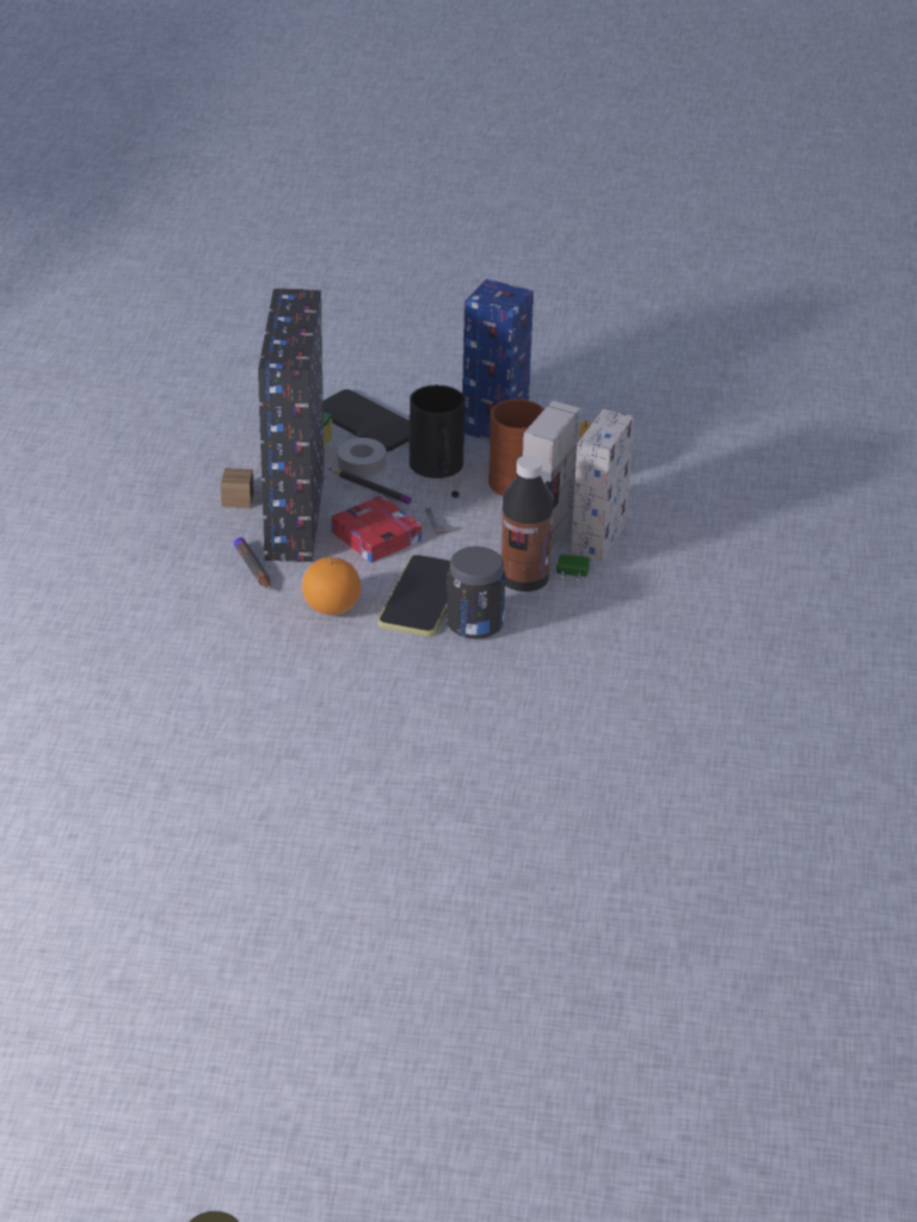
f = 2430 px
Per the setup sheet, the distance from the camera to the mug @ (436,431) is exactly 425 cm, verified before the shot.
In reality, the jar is 9 cm wide.
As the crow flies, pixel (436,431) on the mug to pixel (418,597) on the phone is 38 cm.
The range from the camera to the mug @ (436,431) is 425 cm.
